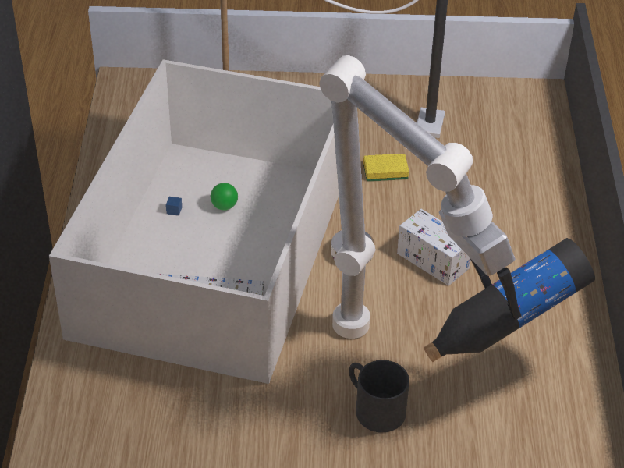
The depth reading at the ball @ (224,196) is 2.7 meters.
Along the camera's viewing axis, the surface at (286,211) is 2.7 meters out.
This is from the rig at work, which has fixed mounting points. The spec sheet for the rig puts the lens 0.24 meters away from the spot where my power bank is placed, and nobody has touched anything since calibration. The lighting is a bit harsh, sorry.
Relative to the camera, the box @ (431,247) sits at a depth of 2.6 meters.
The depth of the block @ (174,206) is 2.7 meters.
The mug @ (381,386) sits 2.4 meters from the camera.
